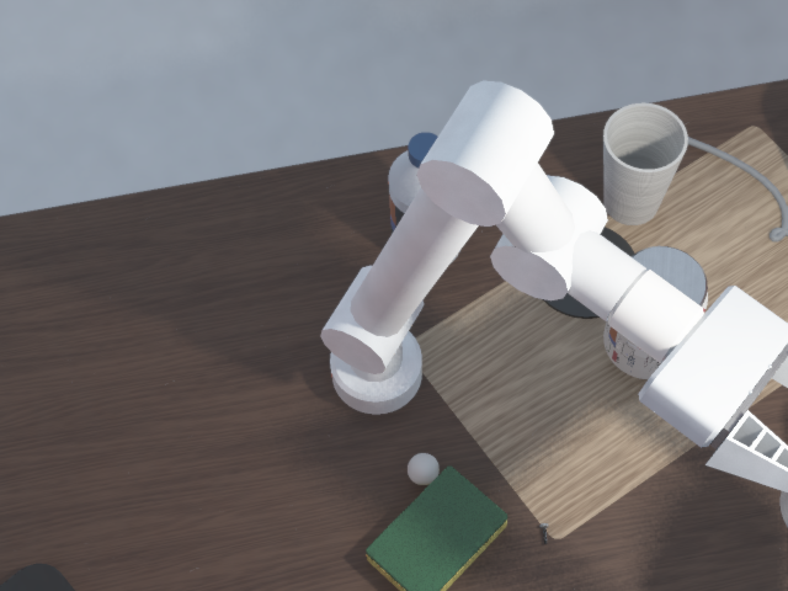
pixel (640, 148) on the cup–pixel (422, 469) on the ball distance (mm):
376
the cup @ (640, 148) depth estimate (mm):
1343
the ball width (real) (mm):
26
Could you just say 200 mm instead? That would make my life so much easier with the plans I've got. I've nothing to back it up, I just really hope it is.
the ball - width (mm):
26
